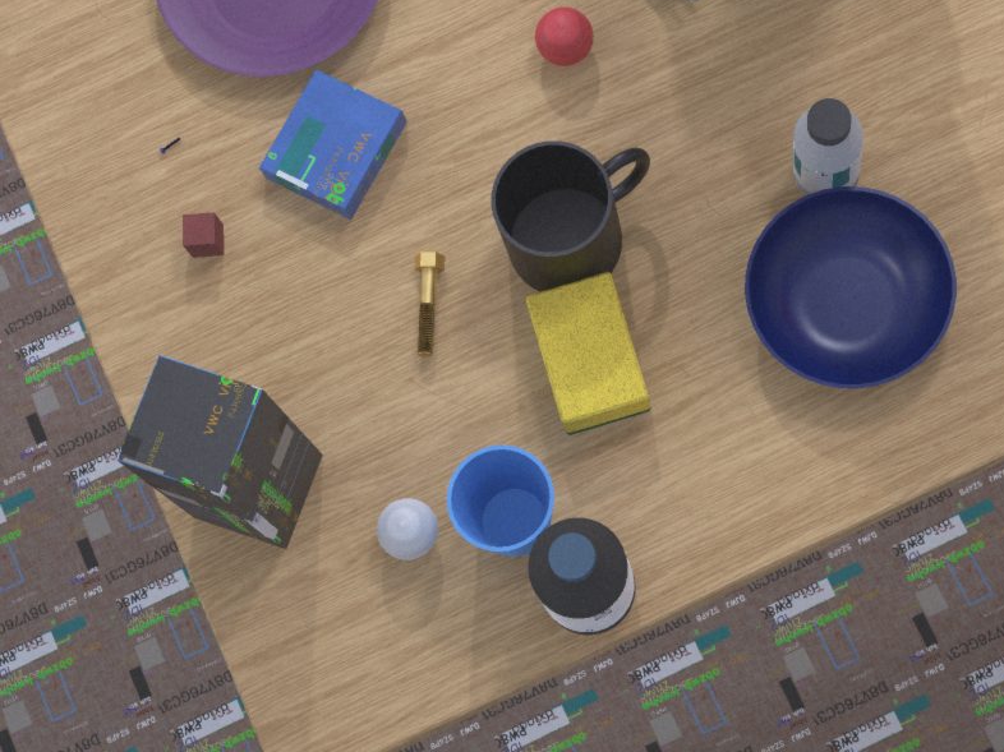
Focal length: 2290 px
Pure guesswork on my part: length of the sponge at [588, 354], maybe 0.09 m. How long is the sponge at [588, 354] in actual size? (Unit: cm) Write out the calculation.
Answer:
Distance ≈ 160.8 cm
Edge pixels: (567, 284), (609, 423)
Apparent size = √((609 - 567)² + (423 - 284)²) = 145 px
Physical size = distance · apparent size / focal length = 160.8 · 145 / 2290 = 10.2 cm
